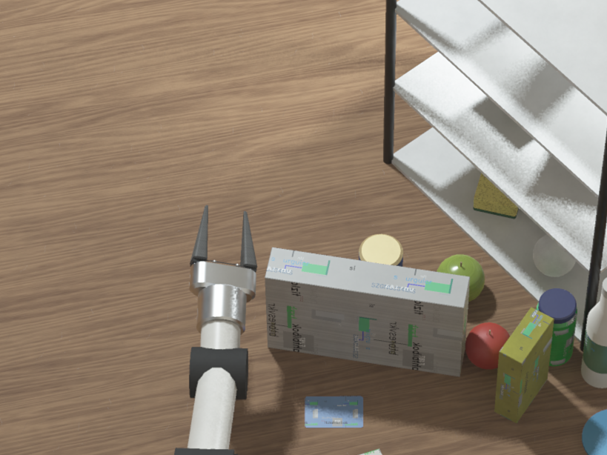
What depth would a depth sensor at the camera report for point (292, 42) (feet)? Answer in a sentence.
Its depth is about 15.2 ft.
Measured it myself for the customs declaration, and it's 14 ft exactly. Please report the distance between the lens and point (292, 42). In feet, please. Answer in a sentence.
That's given as 14 ft.
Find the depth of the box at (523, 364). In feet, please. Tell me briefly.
12.4 ft from the camera.
